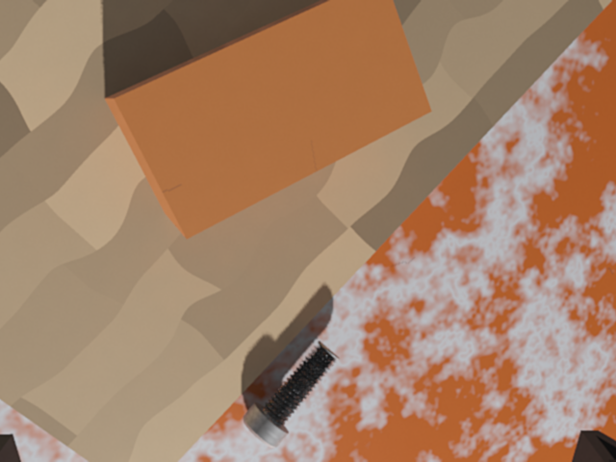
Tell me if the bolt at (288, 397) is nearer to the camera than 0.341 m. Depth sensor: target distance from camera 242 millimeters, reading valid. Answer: Yes.
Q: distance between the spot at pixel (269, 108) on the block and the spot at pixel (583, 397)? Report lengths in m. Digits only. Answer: 0.225
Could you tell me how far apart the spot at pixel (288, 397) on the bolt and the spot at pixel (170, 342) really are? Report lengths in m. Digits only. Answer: 0.049
